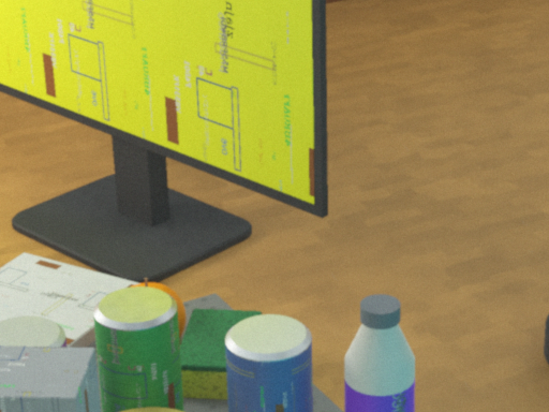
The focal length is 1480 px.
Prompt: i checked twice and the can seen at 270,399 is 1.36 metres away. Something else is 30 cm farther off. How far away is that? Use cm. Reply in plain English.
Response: That comes to 166 cm.

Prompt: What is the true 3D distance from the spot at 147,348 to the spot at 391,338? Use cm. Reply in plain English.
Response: Between the spot at 147,348 and the spot at 391,338, the distance is 24.1 cm.

